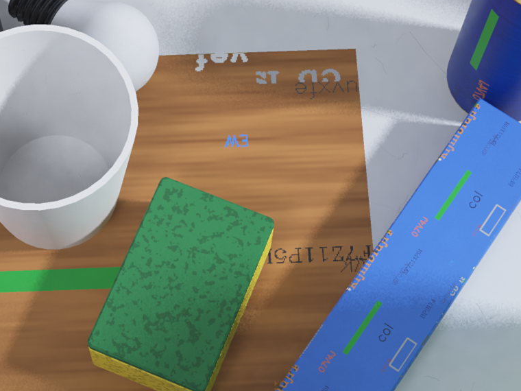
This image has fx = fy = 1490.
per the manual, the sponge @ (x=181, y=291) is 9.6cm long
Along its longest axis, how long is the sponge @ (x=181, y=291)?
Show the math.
Actual size = 9.6 cm (from the question)
Answer: 9.6 cm
